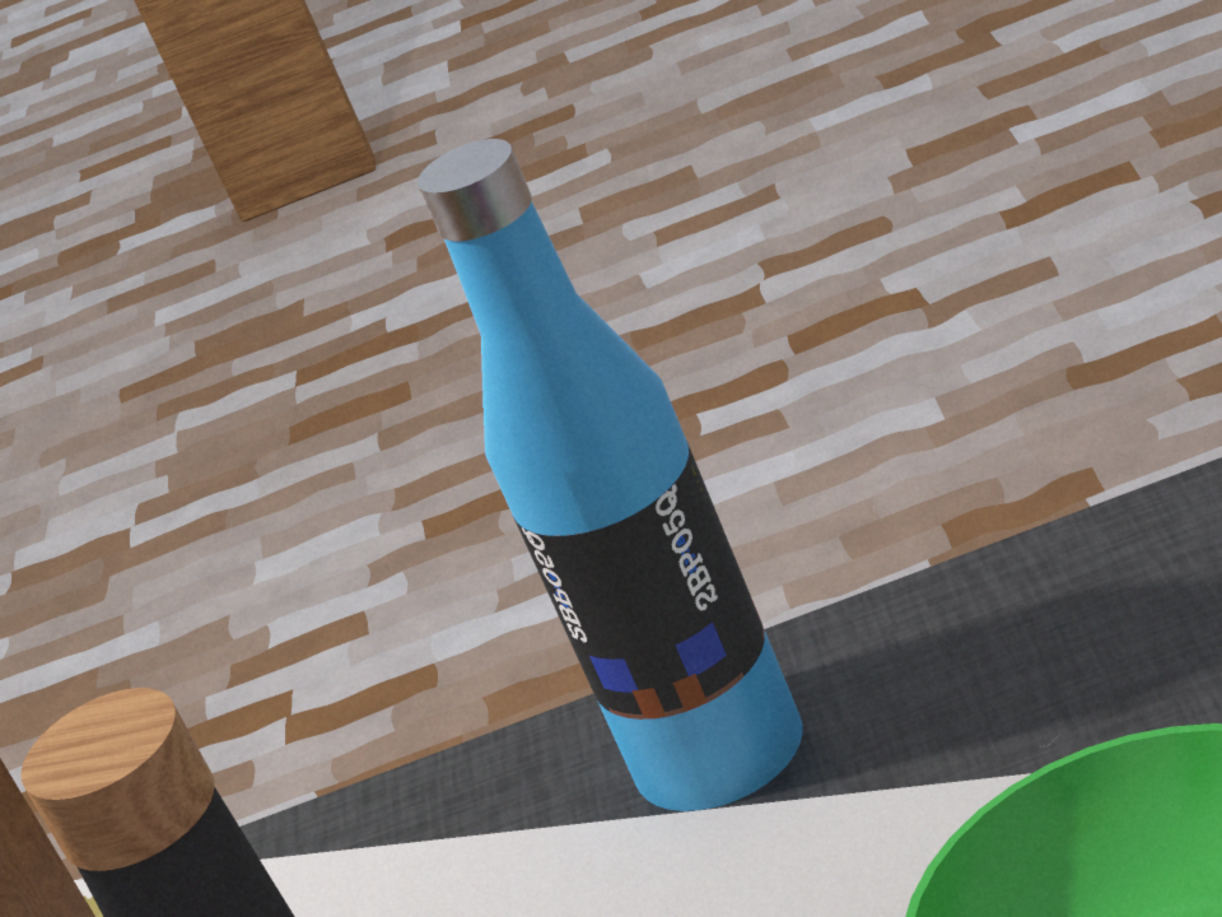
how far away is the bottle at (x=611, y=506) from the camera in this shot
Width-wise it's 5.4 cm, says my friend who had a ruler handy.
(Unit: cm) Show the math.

Real size ≈ 5.4 cm (given)
Edges: (511, 510), (684, 436)
Apparent size = sqrt((684 - 511)^2 + (510 - 436)^2) = 188 px
Focal length ≈ 2840 px
Distance = focal length * real size / apparent size = 2840 * 5.4 / 188 = 81.6 cm
